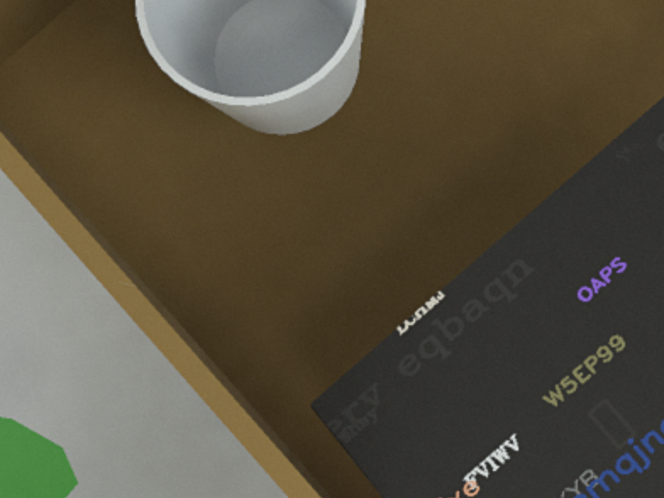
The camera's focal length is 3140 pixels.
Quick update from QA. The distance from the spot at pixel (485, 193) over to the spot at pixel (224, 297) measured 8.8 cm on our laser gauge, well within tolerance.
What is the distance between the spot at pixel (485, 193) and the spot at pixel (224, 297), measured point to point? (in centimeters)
8.8 cm
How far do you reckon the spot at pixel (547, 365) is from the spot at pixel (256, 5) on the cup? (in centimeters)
17.2 cm
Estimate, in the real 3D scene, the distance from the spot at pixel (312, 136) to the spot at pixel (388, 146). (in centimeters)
2.4 cm
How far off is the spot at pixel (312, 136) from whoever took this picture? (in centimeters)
98.9 cm
